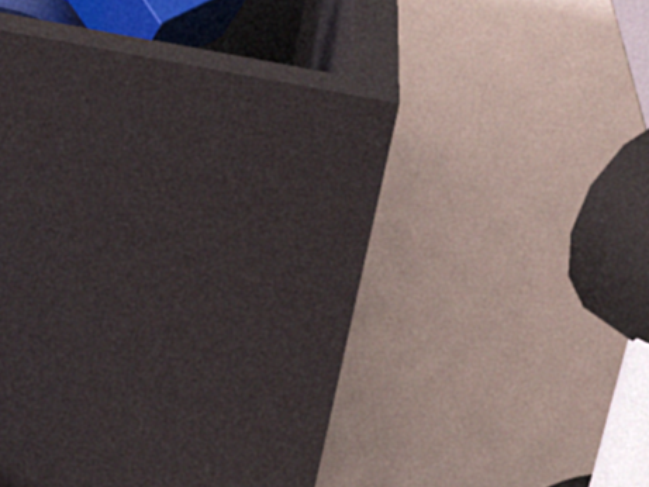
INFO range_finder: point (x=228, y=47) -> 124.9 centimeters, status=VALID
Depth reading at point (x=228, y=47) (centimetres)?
124.9 cm

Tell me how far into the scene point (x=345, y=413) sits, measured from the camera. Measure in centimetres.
approx. 103.4 cm

